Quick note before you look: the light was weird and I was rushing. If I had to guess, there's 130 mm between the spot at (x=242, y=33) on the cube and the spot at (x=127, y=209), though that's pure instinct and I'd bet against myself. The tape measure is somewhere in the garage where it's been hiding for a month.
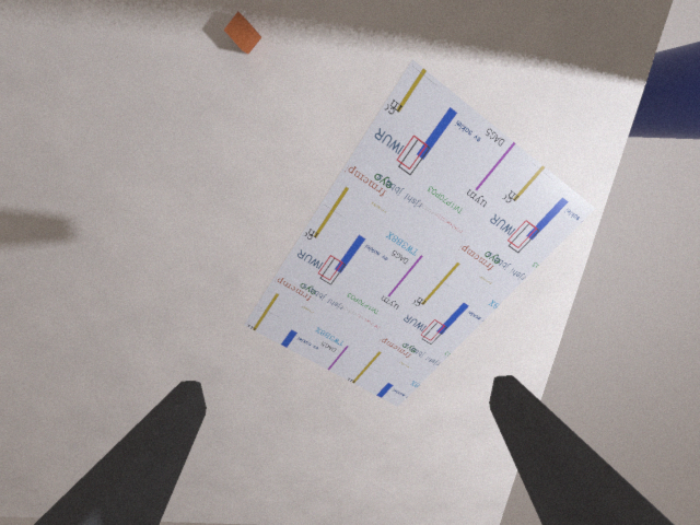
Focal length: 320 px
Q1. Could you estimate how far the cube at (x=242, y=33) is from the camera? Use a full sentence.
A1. The camera is separated from the cube at (x=242, y=33) by 227 mm.

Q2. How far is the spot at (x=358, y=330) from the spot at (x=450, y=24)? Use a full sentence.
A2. The Euclidean distance from the spot at (x=358, y=330) to the spot at (x=450, y=24) measures 283 mm.

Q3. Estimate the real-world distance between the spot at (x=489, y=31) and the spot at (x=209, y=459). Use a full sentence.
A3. The spot at (x=489, y=31) and the spot at (x=209, y=459) are 570 mm apart.

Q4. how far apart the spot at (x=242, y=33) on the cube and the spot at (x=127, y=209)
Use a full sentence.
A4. The 3D distance between the spot at (x=242, y=33) on the cube and the spot at (x=127, y=209) comes to 188 mm.

